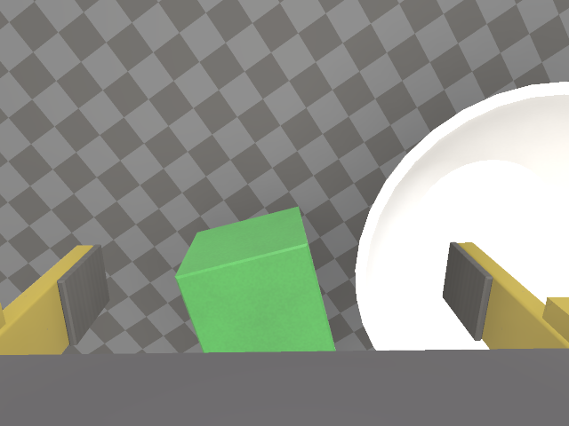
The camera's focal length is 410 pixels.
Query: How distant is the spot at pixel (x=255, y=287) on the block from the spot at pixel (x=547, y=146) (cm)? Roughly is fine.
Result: 10 cm
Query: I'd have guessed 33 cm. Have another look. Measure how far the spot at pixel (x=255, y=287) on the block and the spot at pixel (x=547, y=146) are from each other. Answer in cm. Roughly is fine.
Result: 10 cm
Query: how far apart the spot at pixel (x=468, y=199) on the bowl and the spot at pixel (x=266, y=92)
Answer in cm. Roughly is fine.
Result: 8 cm
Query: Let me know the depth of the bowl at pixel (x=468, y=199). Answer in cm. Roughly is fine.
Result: 14 cm
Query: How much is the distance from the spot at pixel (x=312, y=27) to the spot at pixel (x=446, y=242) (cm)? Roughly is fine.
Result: 8 cm
